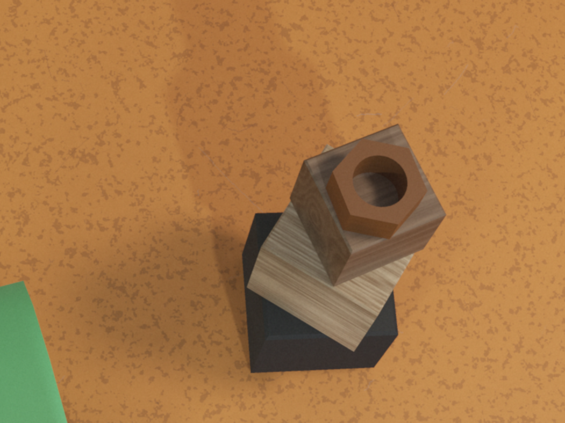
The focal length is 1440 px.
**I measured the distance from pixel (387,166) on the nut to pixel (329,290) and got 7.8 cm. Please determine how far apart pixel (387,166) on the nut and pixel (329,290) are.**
7.8 cm

